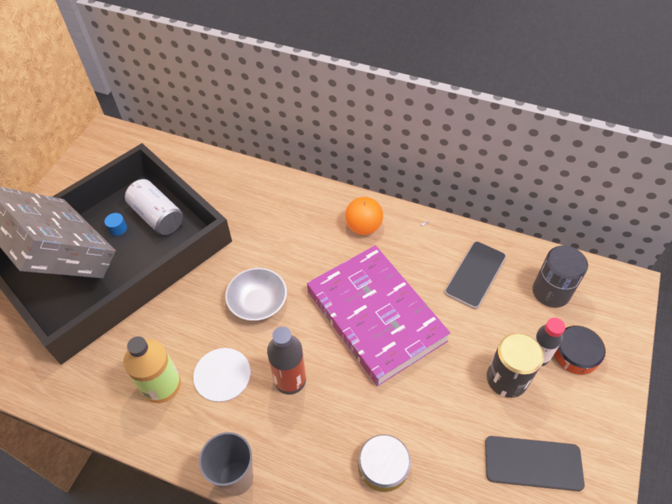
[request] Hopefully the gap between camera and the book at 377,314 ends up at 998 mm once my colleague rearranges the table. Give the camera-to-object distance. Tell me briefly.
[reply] Estimated at 1130 mm.
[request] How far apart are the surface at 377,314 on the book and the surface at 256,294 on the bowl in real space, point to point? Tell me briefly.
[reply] The distance is about 244 mm.
